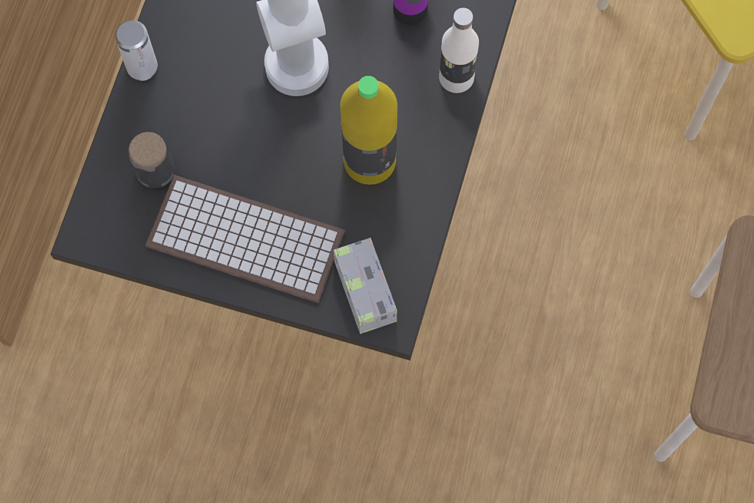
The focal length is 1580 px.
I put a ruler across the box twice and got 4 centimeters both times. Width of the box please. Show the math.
Real size ≈ 4.0 cm, as given
Answer: 4.0 cm
